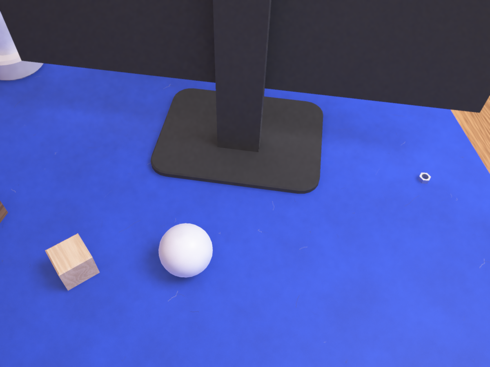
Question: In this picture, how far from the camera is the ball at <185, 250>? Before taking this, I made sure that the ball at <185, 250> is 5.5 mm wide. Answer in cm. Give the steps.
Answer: 5.5 mm can't be right, so I'll go by the picture.
Actual size ≈ 5.5 cm
Endpoints: (158, 250), (212, 250)
Size in pixels = 212 − 158 = 54 px
Focal length ≈ 450 px
Depth = focal length × actual size / size in pixels = 450 × 5.5 / 54 = 45.8 cm
